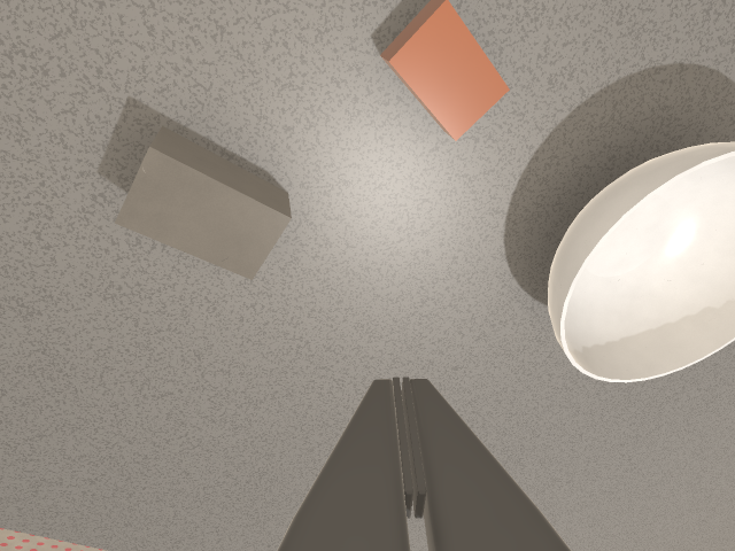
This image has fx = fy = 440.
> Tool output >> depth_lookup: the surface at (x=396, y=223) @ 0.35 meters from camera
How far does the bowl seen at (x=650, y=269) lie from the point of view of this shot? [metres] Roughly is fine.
0.43
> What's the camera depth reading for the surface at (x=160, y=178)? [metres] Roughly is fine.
0.26
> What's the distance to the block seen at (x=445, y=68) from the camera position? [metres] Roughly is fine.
0.27
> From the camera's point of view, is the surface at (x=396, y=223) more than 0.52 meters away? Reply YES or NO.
NO
